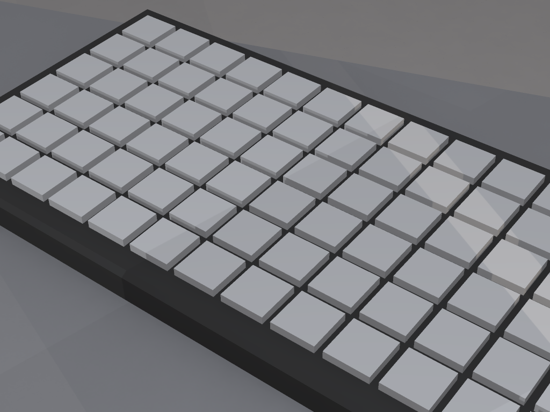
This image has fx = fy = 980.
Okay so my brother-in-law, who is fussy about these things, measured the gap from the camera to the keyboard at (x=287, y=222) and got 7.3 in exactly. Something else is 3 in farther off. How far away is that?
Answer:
10.3 in
